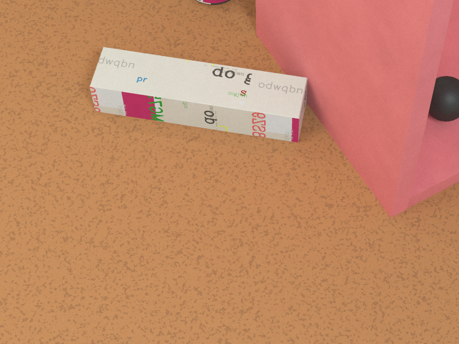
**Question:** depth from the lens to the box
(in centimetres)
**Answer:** 91.7 cm

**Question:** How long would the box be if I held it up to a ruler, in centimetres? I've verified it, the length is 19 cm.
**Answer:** 19 cm

